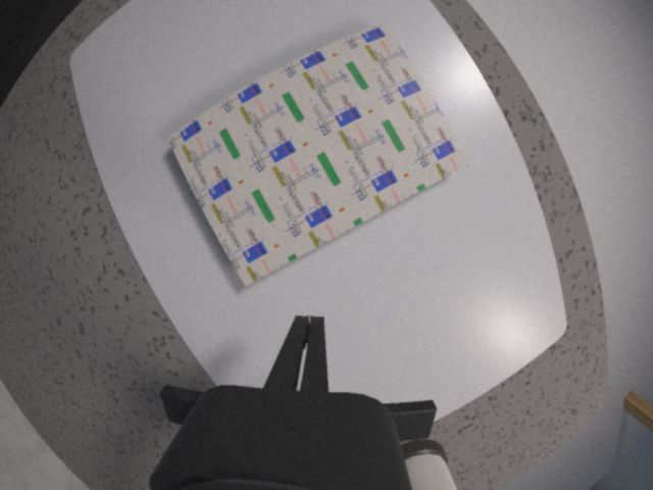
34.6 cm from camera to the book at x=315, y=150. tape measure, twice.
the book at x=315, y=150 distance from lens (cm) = 34.6
